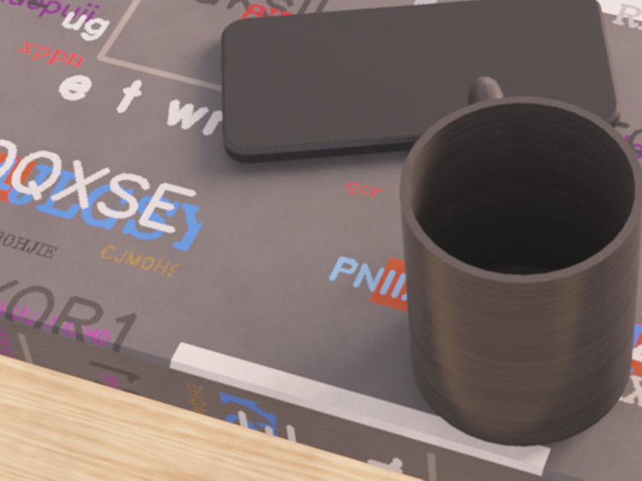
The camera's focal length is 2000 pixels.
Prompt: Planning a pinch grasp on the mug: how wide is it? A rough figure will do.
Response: About 8 centimetres.

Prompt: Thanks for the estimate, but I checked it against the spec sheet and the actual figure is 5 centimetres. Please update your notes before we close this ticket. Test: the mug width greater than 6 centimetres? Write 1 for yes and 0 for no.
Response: 0

